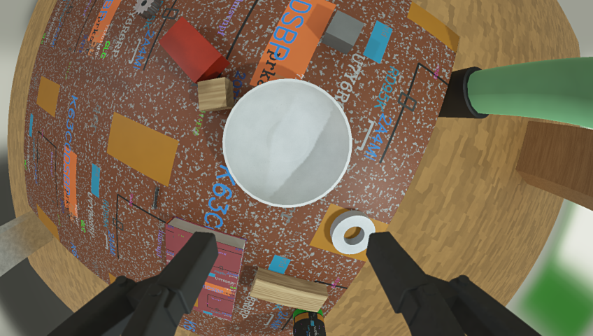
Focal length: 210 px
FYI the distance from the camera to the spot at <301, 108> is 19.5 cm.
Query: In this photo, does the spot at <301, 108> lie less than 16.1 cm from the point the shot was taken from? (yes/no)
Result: No
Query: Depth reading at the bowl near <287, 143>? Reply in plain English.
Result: The camera is 20.7 cm from the bowl near <287, 143>.
